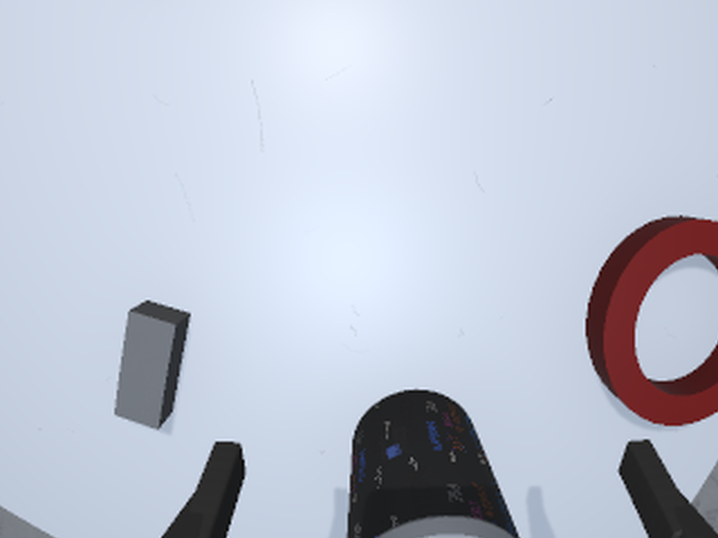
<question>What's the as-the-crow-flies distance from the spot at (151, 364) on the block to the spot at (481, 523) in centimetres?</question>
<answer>~17.2 cm</answer>
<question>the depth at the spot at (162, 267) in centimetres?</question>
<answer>~27.1 cm</answer>
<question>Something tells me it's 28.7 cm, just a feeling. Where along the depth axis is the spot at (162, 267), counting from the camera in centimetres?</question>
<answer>~27.1 cm</answer>
